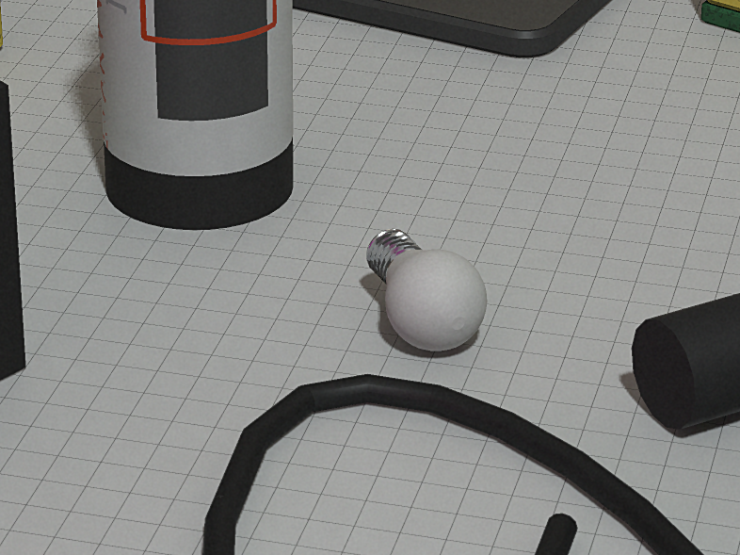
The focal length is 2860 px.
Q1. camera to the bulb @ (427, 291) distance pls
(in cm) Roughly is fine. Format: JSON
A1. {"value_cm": 64}

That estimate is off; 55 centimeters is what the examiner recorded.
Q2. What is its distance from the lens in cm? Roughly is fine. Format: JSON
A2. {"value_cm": 55}

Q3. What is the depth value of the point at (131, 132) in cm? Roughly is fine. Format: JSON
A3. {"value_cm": 60}

